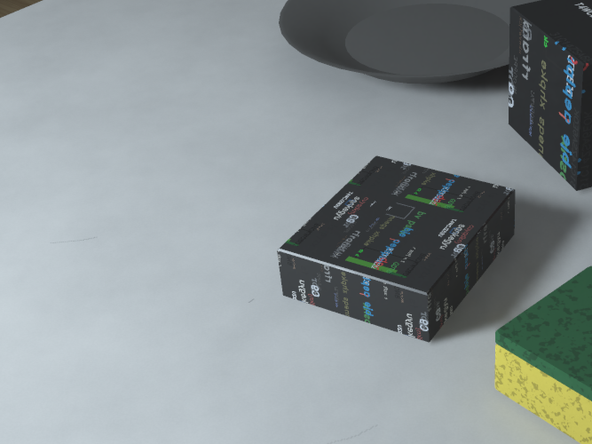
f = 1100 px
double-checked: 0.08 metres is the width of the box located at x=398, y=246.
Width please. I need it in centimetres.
8 centimeters.
